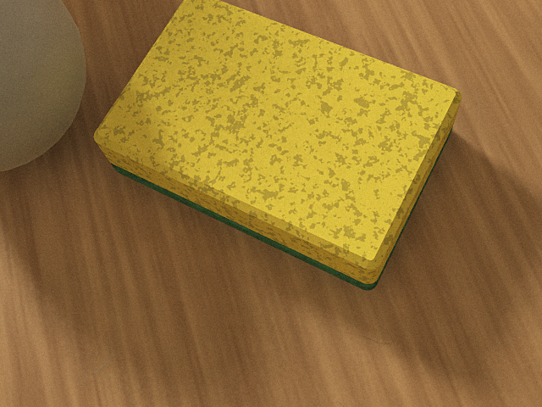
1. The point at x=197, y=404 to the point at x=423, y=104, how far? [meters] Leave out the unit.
0.108
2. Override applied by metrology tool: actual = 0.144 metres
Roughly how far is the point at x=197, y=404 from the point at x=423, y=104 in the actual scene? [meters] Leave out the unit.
0.144
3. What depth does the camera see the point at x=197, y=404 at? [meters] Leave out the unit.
0.265
